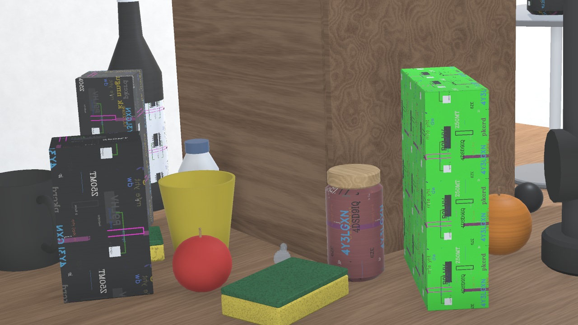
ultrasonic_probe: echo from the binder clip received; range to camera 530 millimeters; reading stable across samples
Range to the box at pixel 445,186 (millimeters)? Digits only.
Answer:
932
